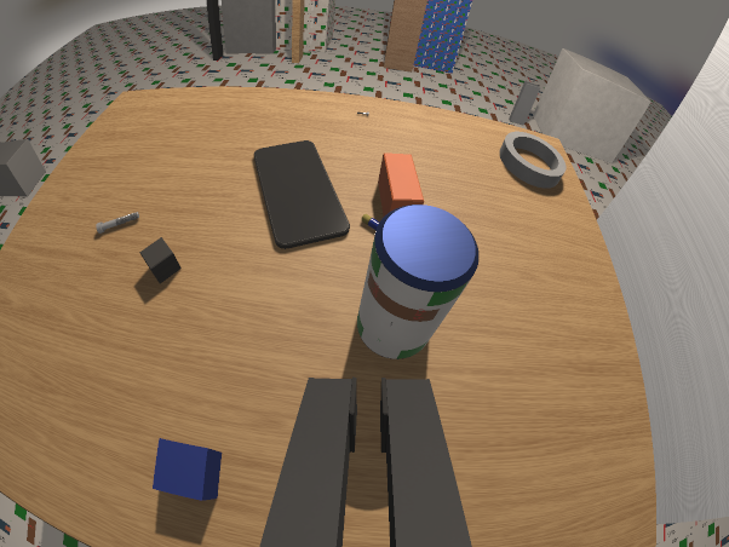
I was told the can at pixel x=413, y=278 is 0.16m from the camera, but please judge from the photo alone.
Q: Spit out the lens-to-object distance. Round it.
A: approximately 0.19m
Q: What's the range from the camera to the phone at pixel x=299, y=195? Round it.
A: approximately 0.37m
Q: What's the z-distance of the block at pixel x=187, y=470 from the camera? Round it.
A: approximately 0.19m
